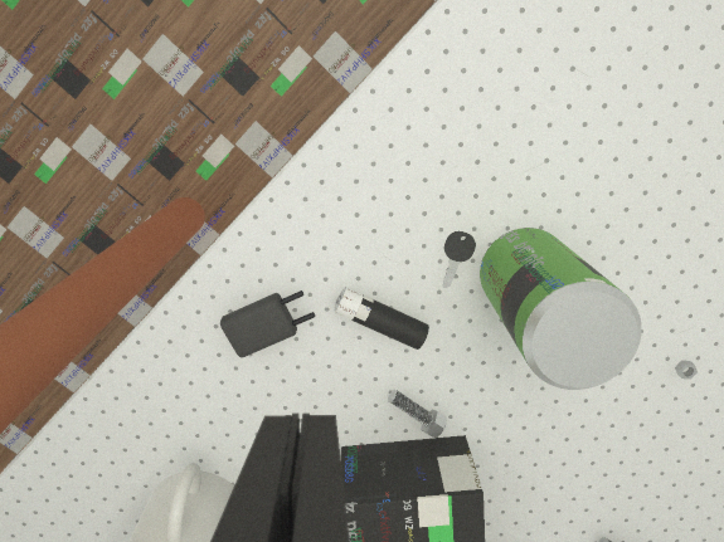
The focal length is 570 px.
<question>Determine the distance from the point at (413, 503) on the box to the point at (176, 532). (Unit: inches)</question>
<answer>approx 6.6 inches</answer>
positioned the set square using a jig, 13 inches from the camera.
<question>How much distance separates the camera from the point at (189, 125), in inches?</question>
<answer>Looks like 51.3 inches.</answer>
